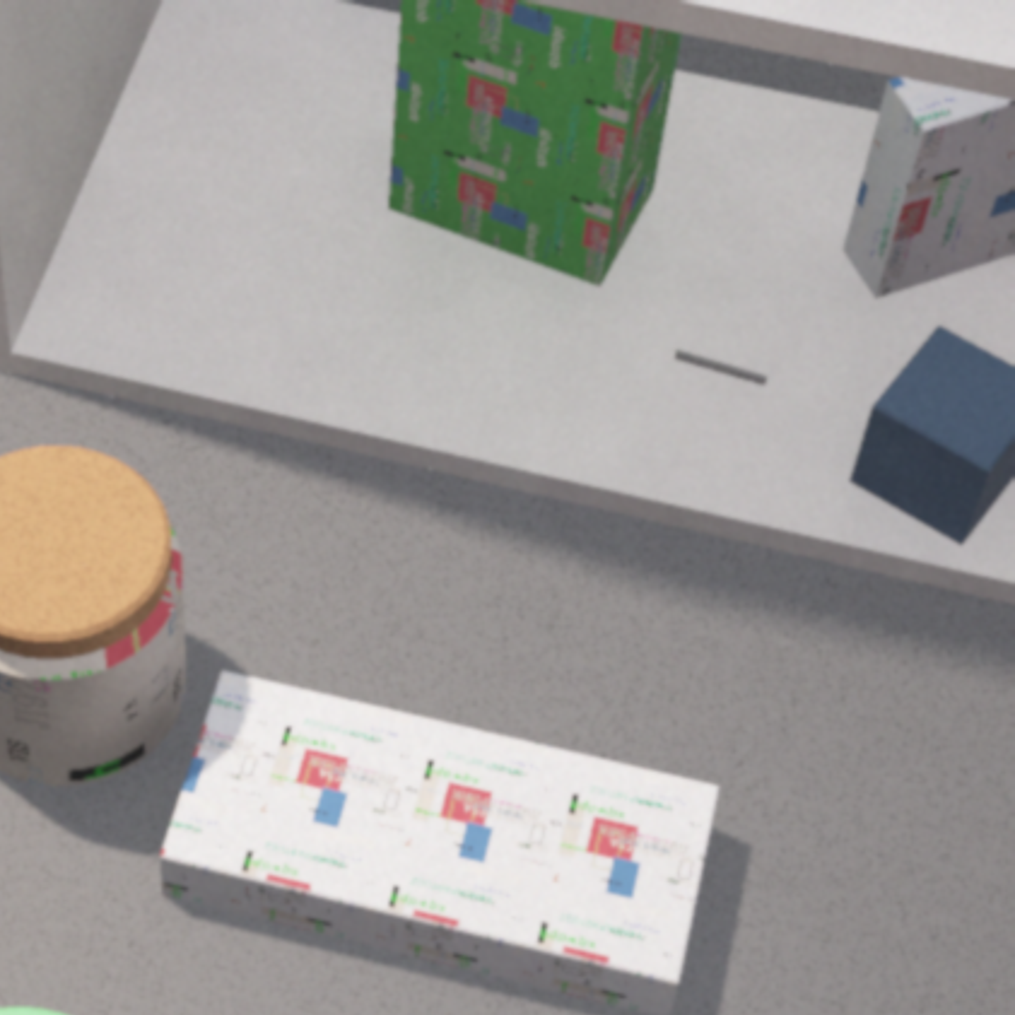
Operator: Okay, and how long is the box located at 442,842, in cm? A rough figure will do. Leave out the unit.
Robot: 18
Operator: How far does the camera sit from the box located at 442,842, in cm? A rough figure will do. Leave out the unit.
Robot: 95
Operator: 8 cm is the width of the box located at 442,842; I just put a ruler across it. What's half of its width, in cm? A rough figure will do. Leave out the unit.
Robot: 4
